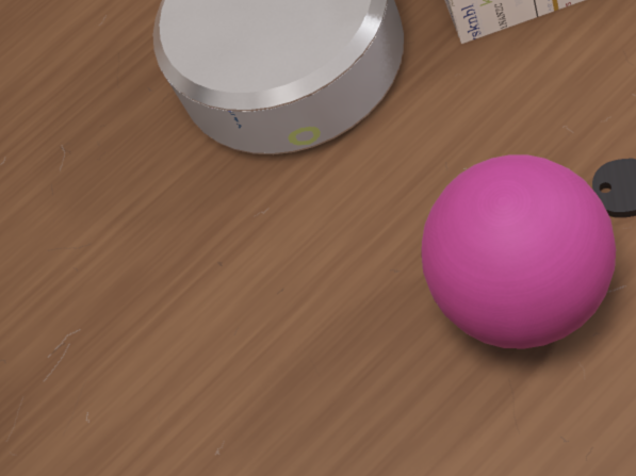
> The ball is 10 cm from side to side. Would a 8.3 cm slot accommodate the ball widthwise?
No.
